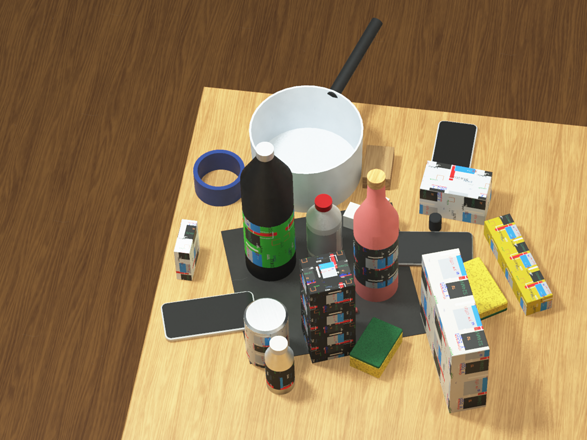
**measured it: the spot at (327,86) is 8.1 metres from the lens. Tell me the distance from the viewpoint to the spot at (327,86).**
8.1 metres

